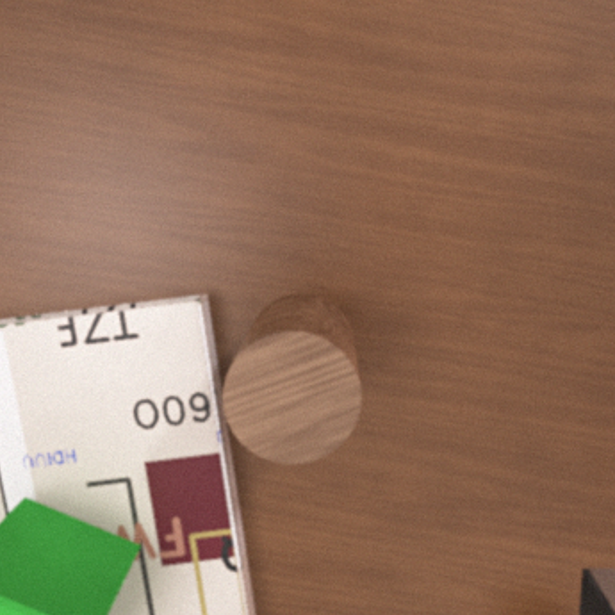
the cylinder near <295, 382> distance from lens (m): 0.157
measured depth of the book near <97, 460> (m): 0.206
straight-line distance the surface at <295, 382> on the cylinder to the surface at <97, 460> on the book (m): 0.088
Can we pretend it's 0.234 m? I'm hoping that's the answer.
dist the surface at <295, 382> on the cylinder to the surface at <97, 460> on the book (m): 0.088
